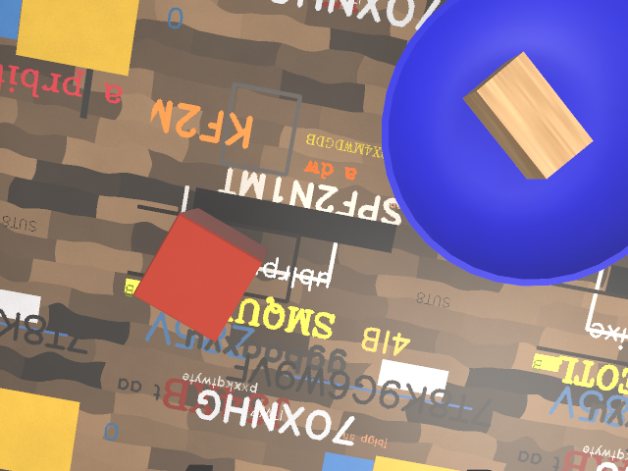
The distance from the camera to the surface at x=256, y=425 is 264 mm.
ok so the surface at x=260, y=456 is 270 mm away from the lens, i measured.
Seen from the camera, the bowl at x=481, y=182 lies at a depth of 253 mm.
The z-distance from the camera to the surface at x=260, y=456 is 270 mm.
